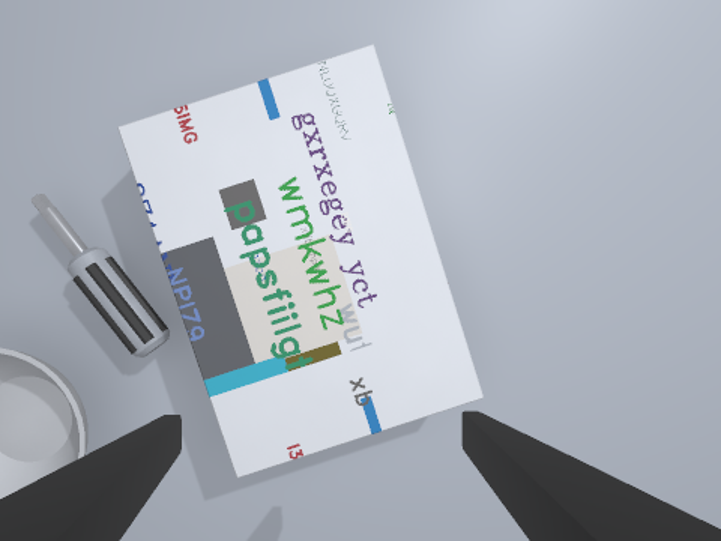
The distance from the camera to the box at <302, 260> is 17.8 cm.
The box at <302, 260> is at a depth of 17.8 cm.
